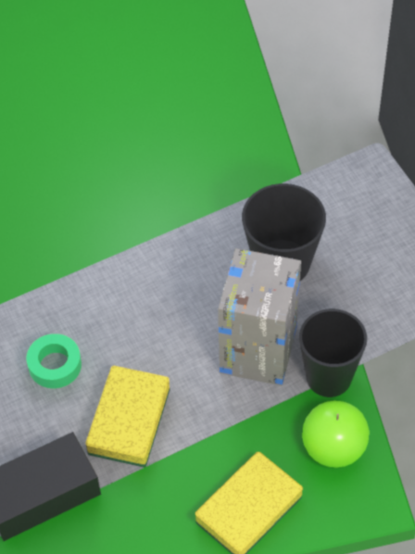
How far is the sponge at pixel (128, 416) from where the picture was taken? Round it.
1.5 meters.
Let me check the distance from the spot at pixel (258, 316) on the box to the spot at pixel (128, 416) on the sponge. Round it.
0.2 meters.
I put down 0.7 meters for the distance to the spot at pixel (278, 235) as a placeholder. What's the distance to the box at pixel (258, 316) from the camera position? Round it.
1.4 meters.
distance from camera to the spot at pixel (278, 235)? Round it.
1.6 meters.
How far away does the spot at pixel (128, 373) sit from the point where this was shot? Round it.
1.5 meters.
